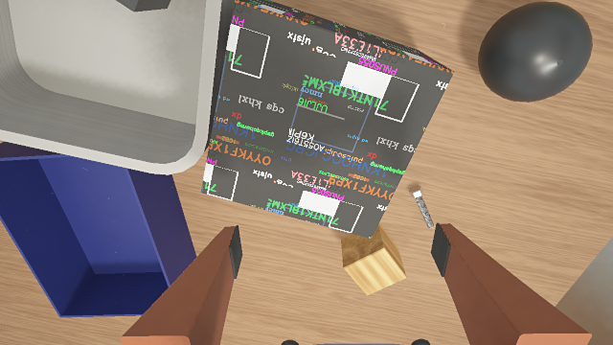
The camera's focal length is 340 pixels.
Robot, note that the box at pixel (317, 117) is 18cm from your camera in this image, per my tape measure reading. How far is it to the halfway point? 9cm
